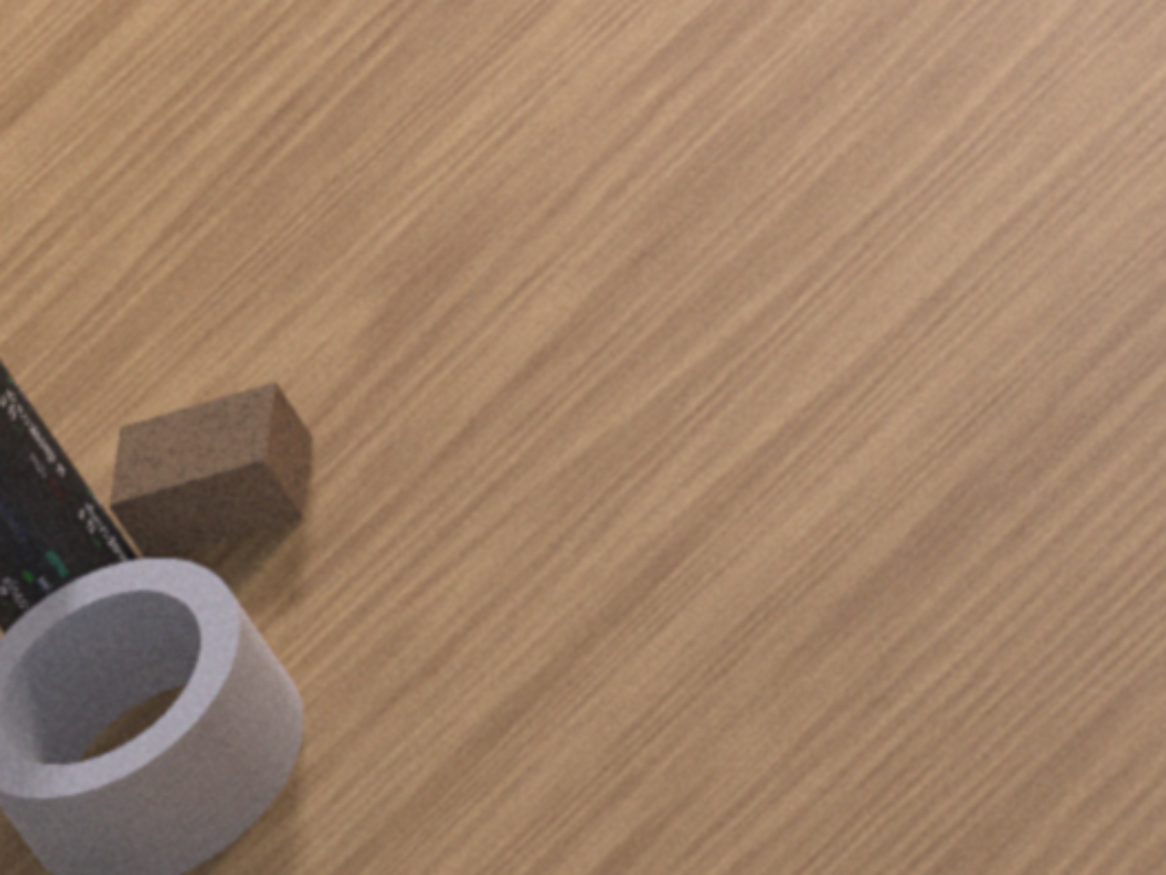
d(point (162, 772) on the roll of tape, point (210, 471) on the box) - 0.15 m
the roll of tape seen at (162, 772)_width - 0.1 m
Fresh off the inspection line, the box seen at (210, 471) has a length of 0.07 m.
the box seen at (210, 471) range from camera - 3.16 m
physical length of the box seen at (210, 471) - 0.07 m
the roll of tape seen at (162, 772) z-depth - 3.05 m
